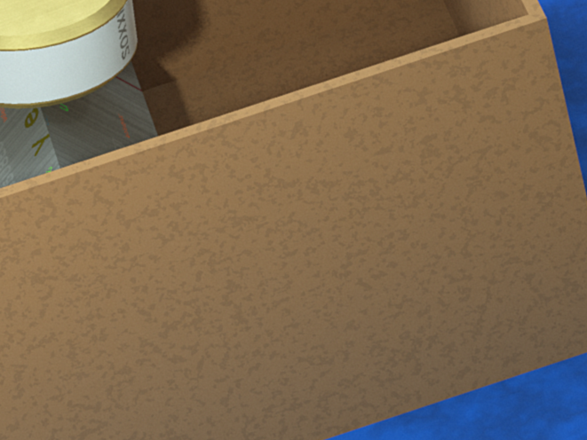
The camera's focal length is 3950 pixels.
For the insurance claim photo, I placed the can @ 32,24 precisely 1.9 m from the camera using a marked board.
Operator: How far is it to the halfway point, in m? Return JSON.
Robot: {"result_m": 0.95}
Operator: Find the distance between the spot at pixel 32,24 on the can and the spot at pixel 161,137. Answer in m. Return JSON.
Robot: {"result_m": 0.17}
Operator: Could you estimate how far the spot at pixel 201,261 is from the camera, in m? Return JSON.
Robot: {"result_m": 1.8}
